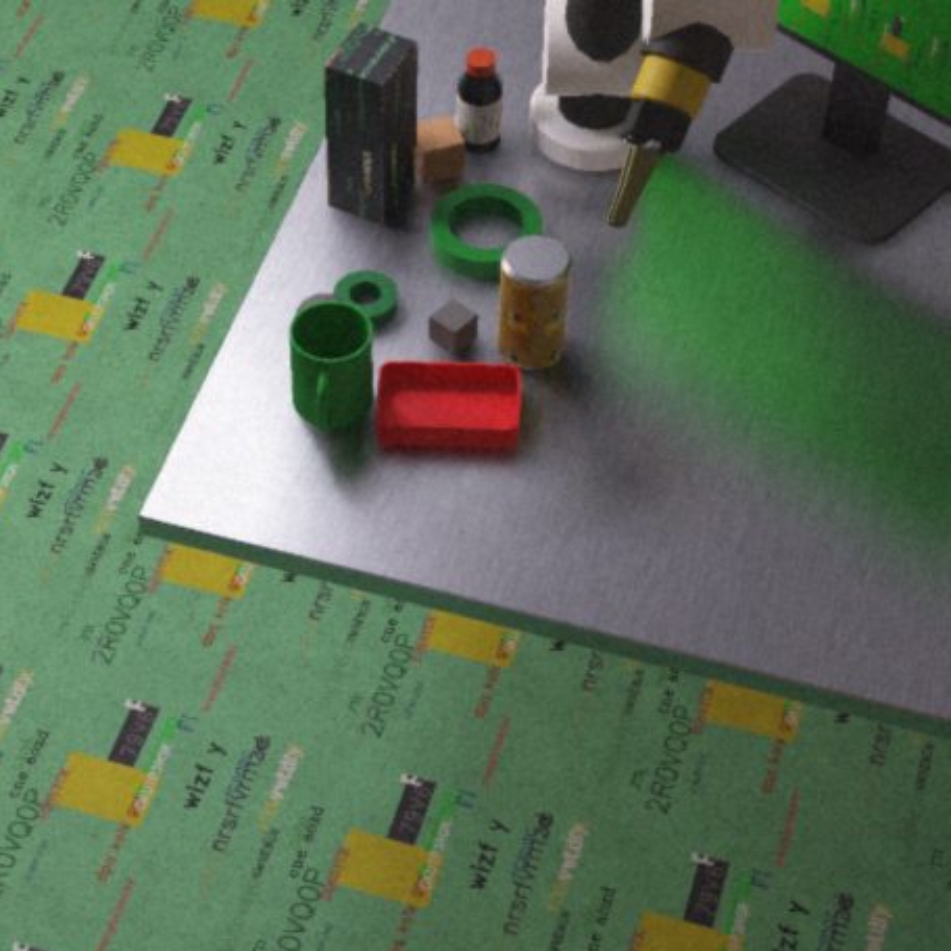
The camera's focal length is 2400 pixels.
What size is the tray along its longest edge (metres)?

0.13 m.

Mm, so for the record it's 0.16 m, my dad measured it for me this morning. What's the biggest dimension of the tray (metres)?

0.16 m.

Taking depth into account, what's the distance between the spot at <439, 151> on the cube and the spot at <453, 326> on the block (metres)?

0.29 m.

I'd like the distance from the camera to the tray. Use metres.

2.75 m.

